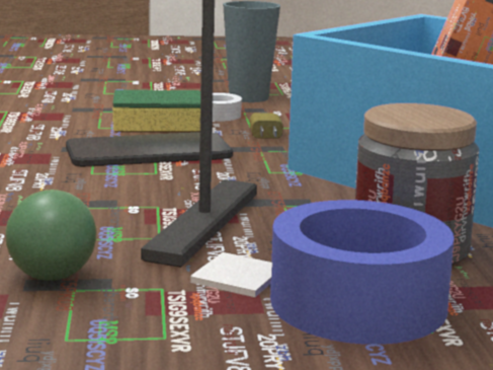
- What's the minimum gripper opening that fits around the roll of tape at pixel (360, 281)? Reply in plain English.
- Around 4.1 inches, I'd say.
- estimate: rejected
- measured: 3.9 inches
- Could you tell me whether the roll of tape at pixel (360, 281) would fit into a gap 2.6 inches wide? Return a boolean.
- false
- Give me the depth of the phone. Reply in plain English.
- 33.8 inches from the camera.
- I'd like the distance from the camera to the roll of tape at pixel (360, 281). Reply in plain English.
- 20.7 inches.
